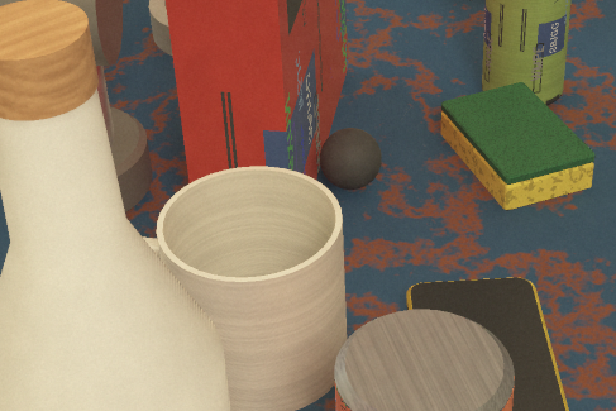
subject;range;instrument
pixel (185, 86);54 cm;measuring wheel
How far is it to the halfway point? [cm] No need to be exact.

27

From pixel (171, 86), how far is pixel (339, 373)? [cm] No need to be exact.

37

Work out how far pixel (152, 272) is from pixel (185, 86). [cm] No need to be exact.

26

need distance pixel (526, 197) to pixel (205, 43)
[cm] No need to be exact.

19

